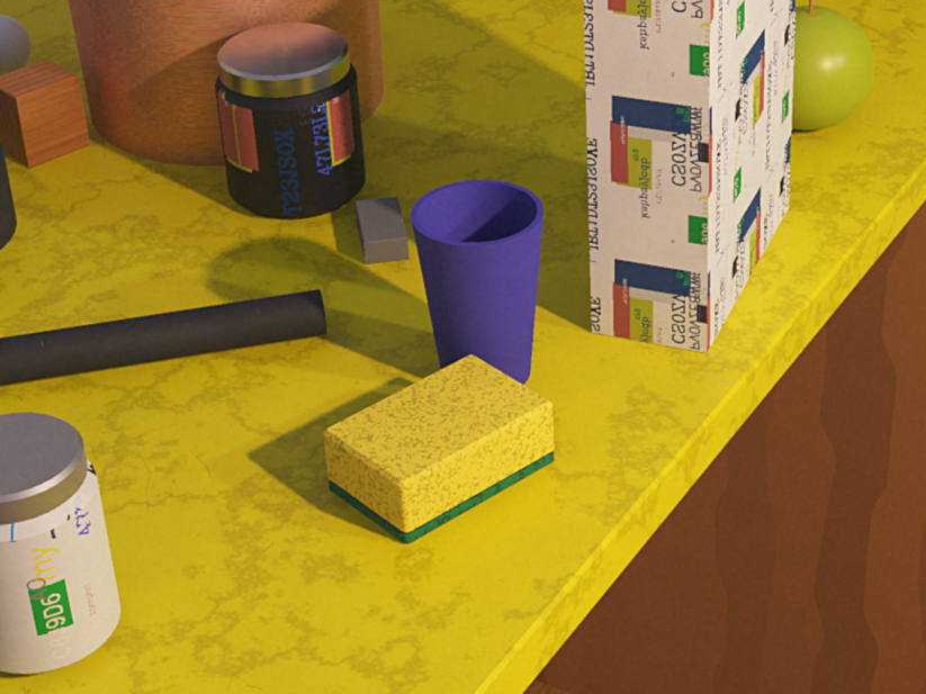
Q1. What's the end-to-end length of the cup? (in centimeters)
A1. 9.1 centimeters

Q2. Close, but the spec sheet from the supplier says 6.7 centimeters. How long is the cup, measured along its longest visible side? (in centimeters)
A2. 6.7 centimeters

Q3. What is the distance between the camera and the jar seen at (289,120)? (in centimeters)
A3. 87 centimeters

